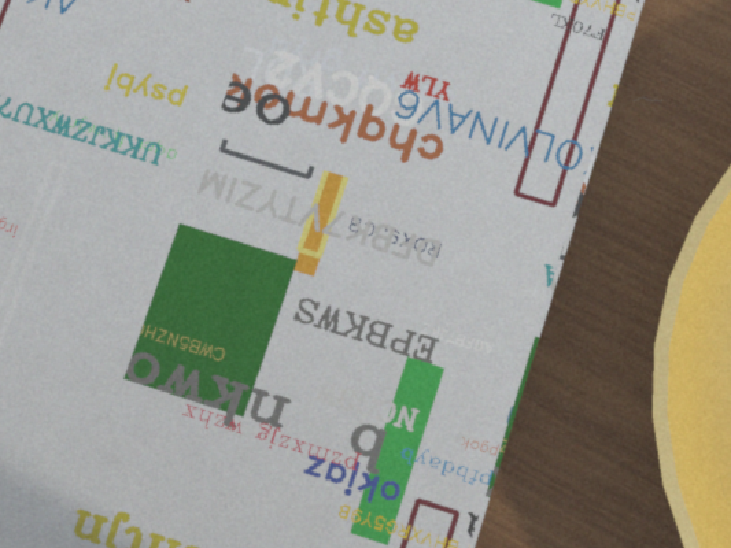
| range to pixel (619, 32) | 64.4 cm |
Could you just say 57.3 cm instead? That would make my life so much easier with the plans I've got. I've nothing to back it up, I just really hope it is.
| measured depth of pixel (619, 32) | 64.4 cm |
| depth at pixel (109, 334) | 61.6 cm |
